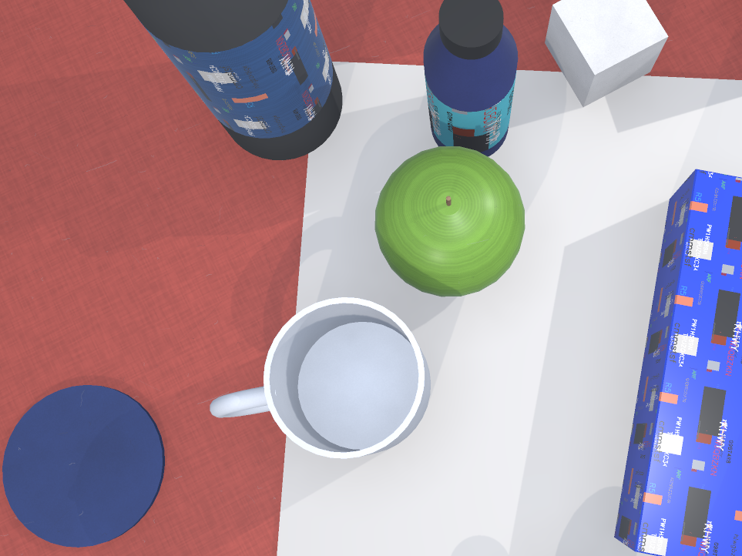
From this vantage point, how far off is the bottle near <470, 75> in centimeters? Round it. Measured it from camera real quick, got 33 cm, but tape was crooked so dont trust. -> 42
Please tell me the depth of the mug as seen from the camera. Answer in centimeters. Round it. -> 50
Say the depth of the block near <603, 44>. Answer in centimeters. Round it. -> 48
